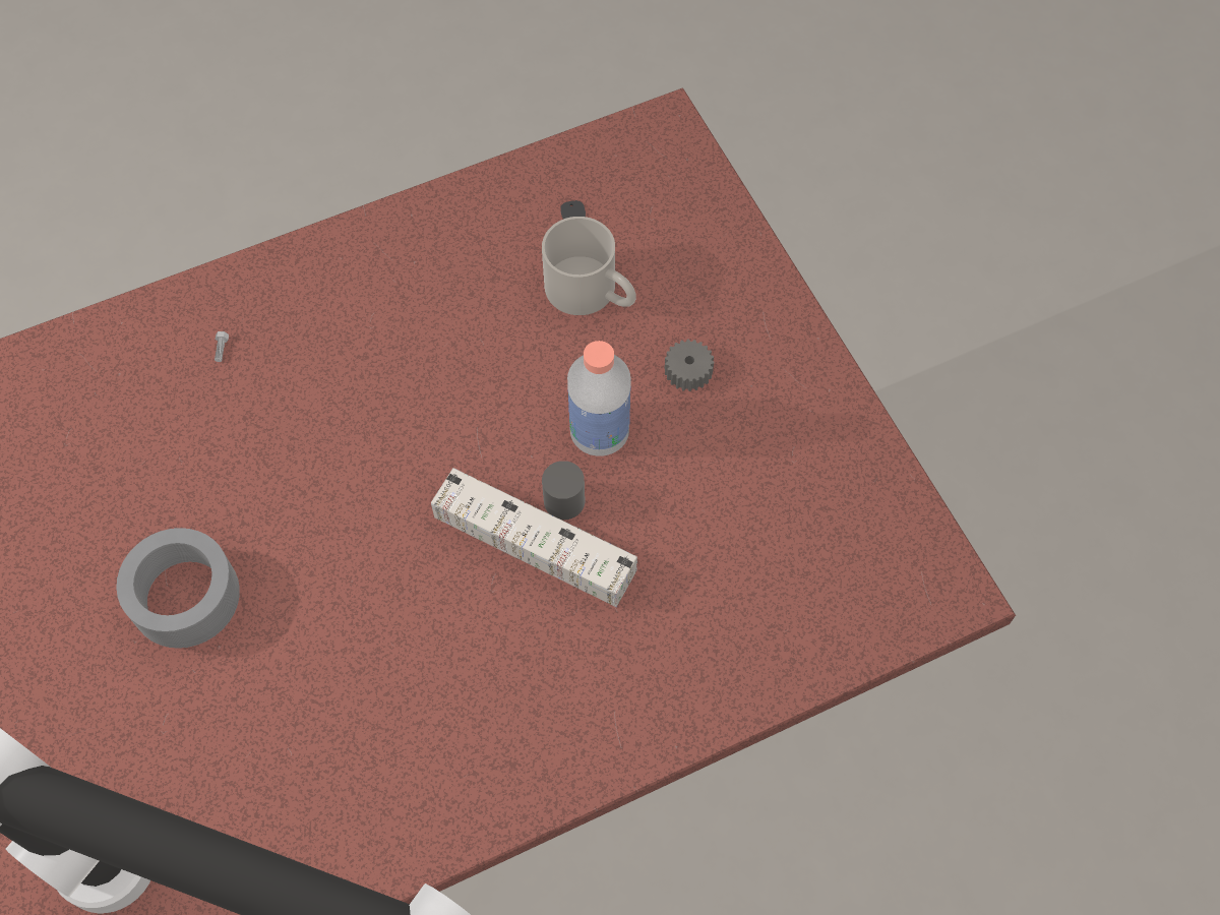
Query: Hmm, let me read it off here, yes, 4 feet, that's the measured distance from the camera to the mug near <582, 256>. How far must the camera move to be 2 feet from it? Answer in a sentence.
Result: That would be 2 feet.
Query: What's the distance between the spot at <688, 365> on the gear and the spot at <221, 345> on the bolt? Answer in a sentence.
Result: From the spot at <688, 365> on the gear to the spot at <221, 345> on the bolt it is 1.2 feet.
